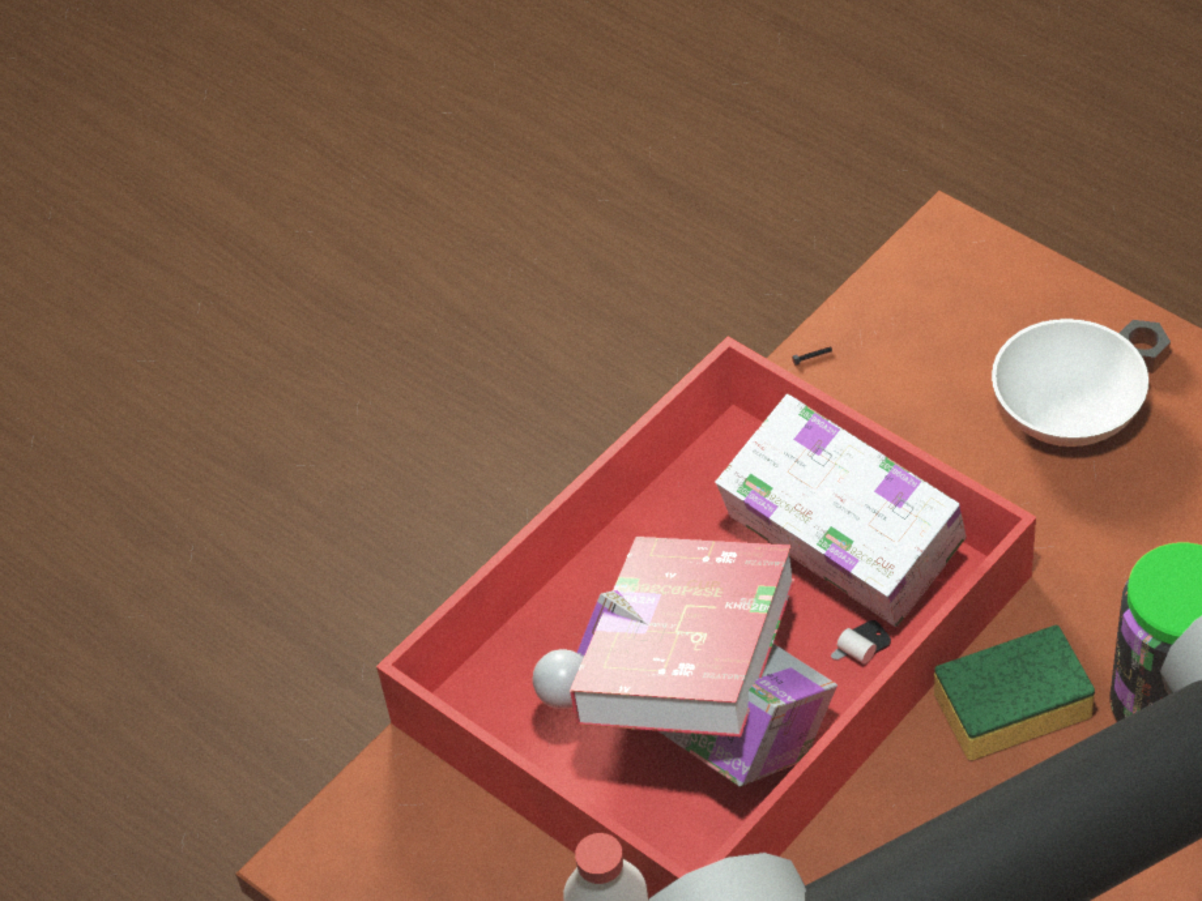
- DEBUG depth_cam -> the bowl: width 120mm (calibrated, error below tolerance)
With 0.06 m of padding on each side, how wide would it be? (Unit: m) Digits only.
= 0.24
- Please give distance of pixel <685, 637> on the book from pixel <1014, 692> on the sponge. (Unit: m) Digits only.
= 0.24
